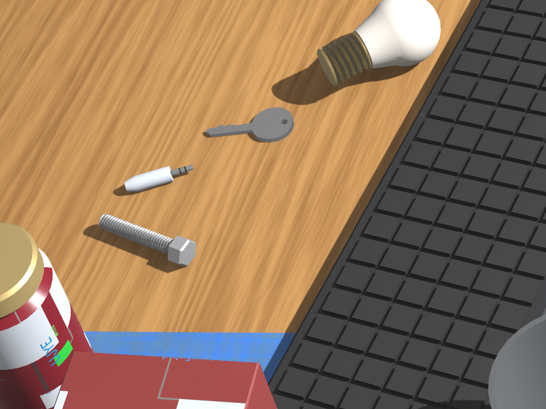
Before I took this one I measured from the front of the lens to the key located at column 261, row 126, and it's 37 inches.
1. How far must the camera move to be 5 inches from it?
32 inches
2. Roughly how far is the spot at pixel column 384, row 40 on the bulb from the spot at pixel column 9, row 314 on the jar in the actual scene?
9.7 inches
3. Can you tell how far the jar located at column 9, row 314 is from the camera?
30.2 inches
